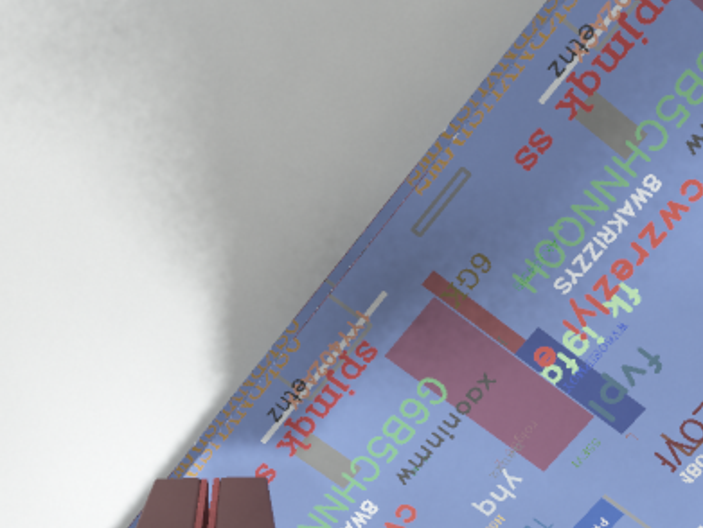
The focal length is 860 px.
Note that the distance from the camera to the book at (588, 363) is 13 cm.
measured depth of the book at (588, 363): 13 cm
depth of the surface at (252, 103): 12.6 cm
